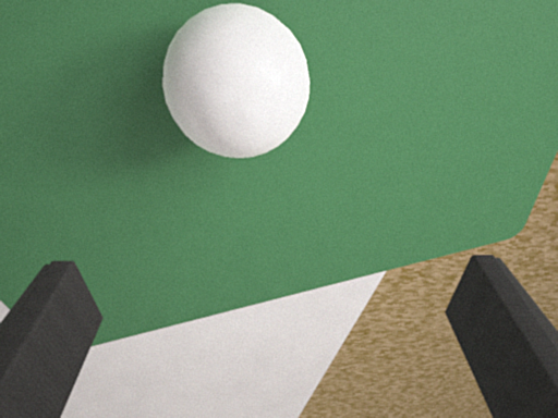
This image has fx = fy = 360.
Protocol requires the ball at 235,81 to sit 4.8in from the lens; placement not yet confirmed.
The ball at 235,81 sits 5.3in from the camera.
